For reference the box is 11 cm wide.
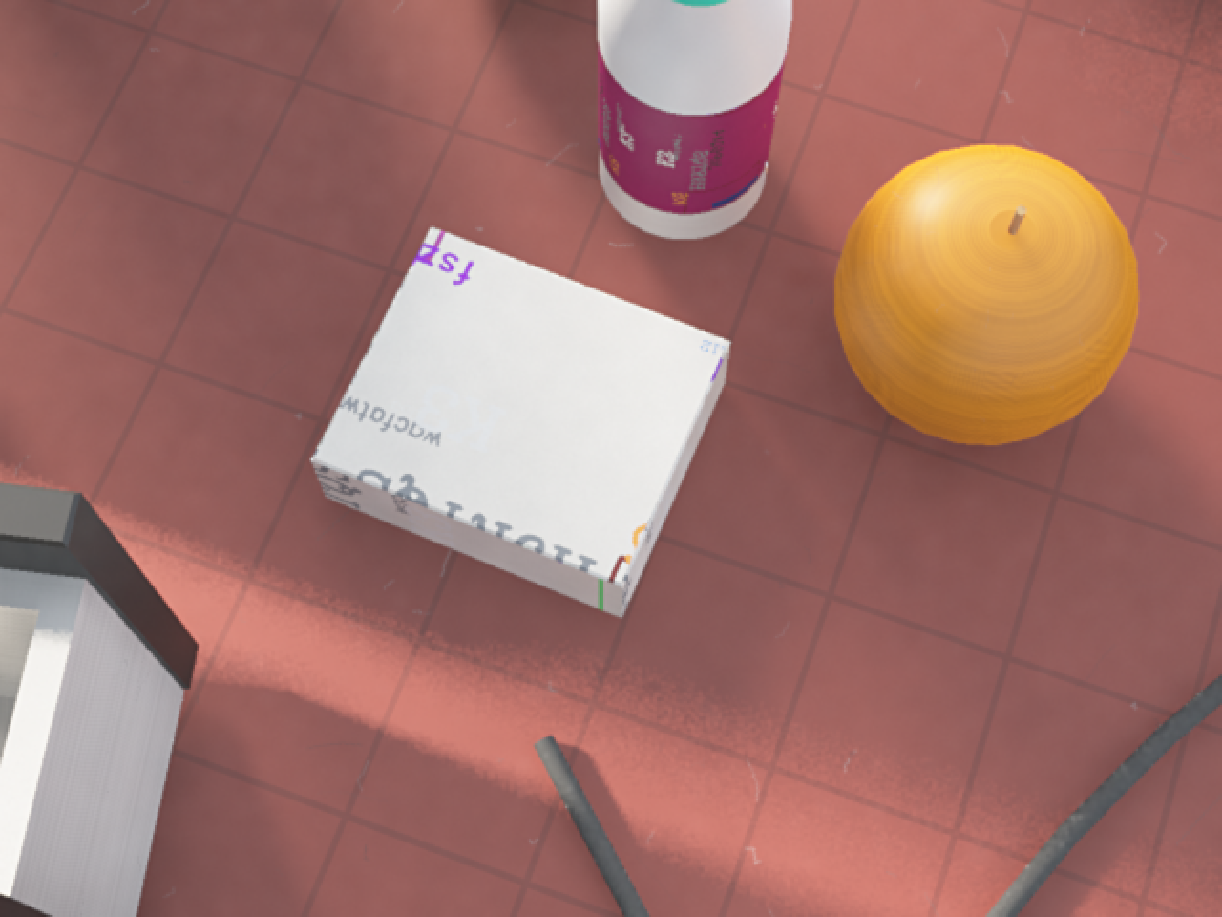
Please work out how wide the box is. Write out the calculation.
Real span ≈ 11.0 cm (from the question)
No estimate is needed, so the answer is 11.0 cm.
